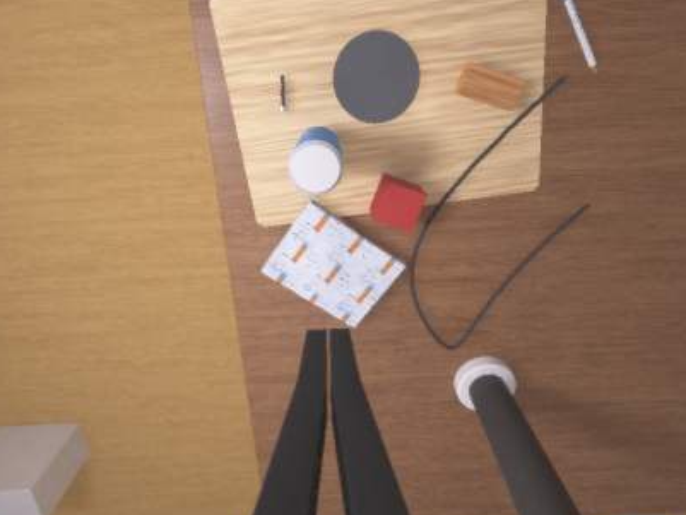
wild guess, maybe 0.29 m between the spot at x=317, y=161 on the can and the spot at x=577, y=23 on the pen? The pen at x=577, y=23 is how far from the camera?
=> 0.445 m.
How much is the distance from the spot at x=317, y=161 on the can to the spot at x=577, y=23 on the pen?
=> 0.346 m.
